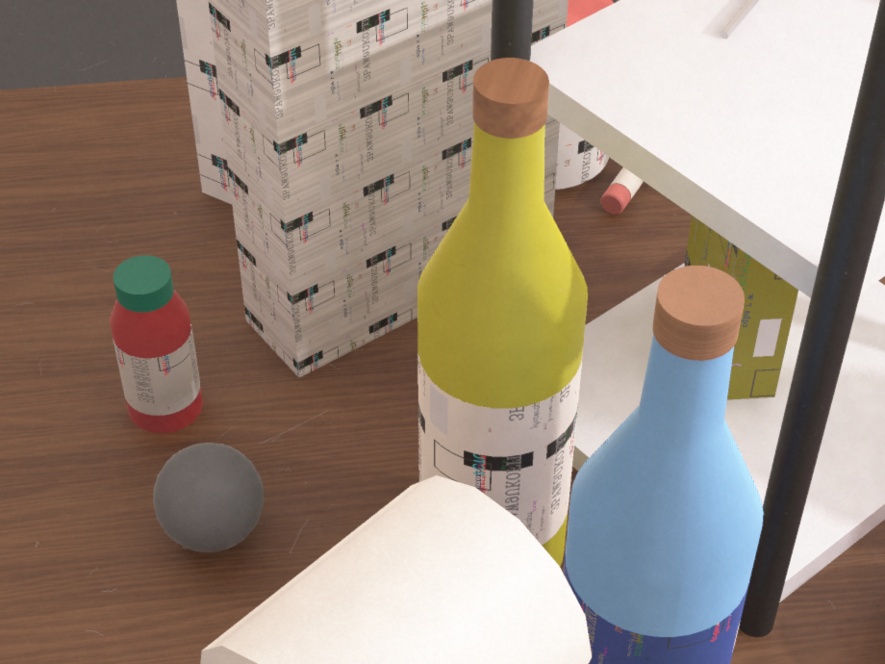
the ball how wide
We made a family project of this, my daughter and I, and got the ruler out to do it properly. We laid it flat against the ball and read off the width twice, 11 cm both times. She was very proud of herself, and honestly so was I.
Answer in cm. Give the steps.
True size = 11.0 cm, as given
Answer: 11.0 cm
